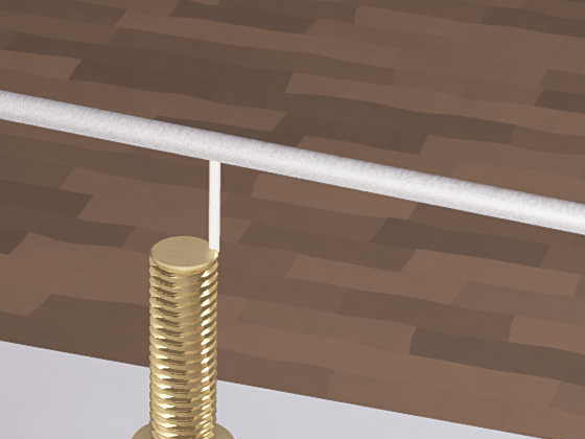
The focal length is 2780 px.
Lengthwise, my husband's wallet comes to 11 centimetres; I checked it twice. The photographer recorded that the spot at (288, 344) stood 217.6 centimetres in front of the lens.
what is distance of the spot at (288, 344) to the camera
217.6 centimetres
